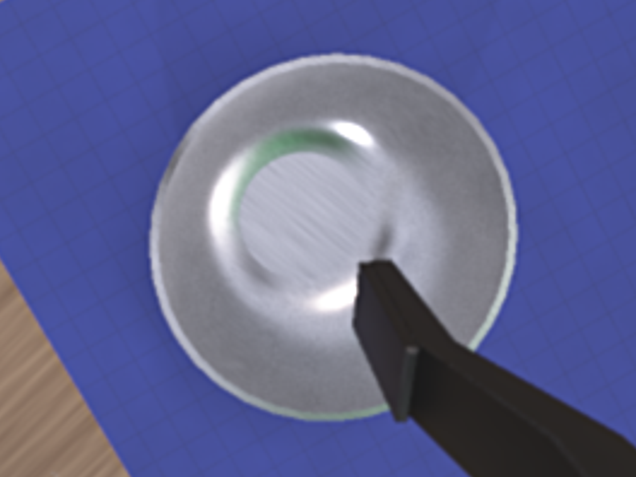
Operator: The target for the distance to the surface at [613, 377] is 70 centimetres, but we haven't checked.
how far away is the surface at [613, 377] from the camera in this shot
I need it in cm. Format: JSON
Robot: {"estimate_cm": 38.9}
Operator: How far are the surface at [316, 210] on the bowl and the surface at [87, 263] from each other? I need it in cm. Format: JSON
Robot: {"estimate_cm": 10.5}
